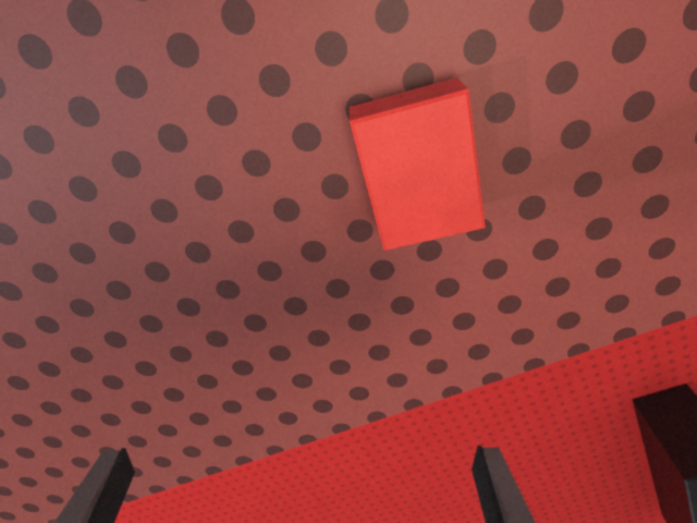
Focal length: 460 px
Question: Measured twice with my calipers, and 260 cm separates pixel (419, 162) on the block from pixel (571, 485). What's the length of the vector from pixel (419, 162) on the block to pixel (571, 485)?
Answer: 260 cm.

